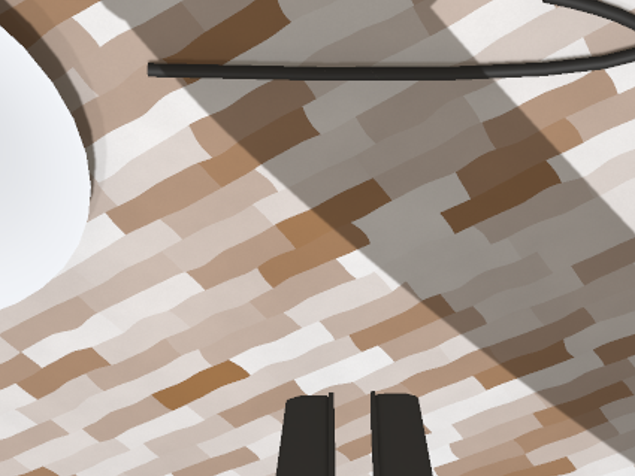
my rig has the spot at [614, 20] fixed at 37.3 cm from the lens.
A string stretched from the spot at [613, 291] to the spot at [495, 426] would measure 14 cm.
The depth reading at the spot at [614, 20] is 37.3 cm.
